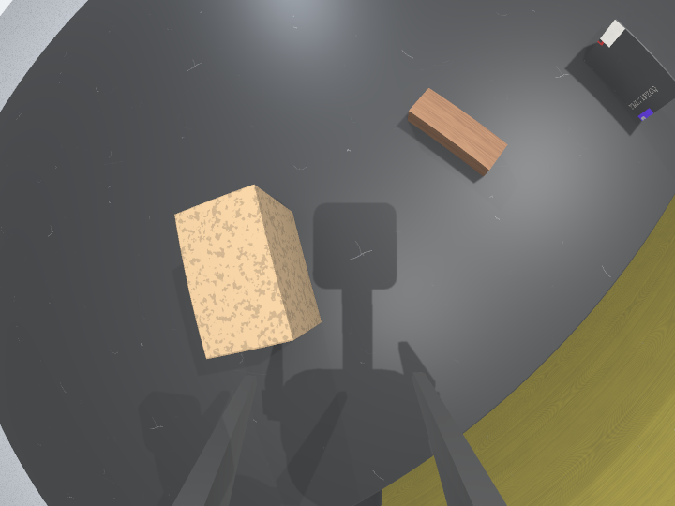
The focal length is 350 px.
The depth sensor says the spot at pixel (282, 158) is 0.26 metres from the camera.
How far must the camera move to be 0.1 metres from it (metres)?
It works out to 0.16 metres.
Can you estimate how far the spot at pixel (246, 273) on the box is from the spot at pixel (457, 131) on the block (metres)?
I get 0.173 metres.
